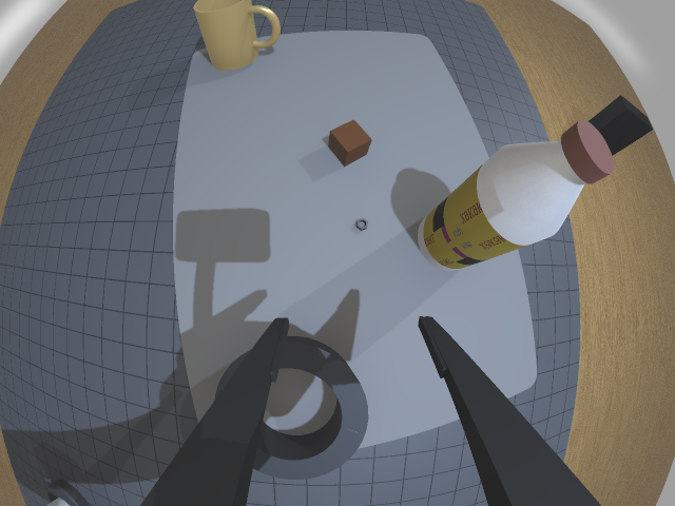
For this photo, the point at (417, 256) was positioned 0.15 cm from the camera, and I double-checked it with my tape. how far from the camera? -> That 0.15 cm doesn't fit this picture. I'd estimate 26 cm.
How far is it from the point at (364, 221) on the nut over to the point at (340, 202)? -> 3 cm.
